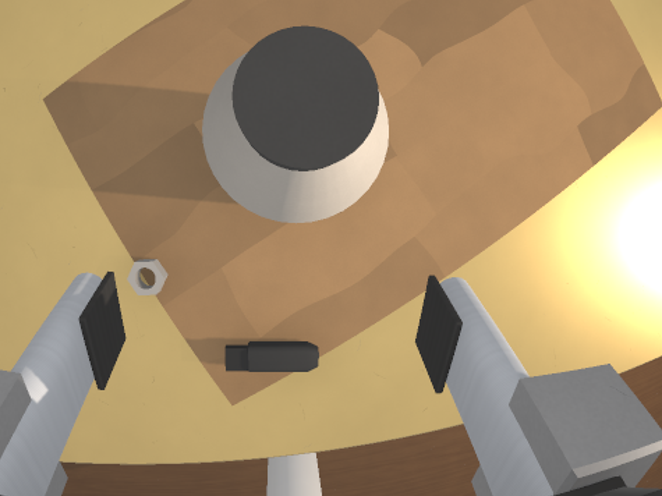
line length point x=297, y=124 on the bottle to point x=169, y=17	201 mm.
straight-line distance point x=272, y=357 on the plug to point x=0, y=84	244 mm.
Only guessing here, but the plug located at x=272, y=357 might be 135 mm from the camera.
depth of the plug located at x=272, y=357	248 mm.
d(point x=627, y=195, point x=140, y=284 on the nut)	333 mm.
